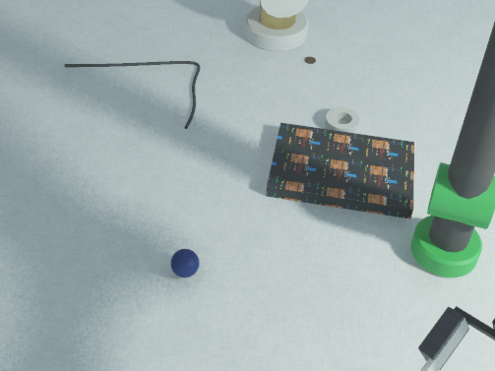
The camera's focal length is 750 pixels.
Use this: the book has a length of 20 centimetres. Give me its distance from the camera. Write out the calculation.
Real size ≈ 20.0 cm (from the question)
Edges: (273, 159), (414, 180)
Apparent size = √((414 - 273)² + (180 - 159)²) = 143 px
Depth = focal length × real size / apparent size = 750 × 20.0 / 143 = 104.9 cm
